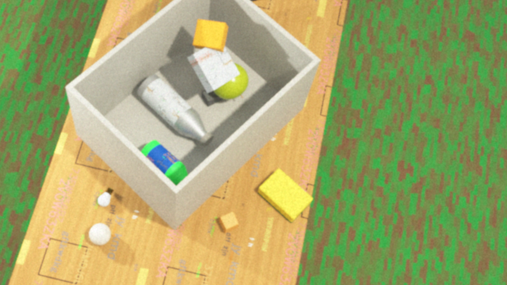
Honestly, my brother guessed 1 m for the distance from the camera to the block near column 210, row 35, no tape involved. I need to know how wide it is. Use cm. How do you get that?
Depth ≈ 158.5 cm
Opposite edges: (195, 33), (226, 37)
Size in pixels = sqrt((226 - 195)^2 + (37 - 33)^2) = 31 px
Focal length ≈ 780 px
Real size = depth * size in pixels / focal length = 158.5 * 31 / 780 = 6.3 cm
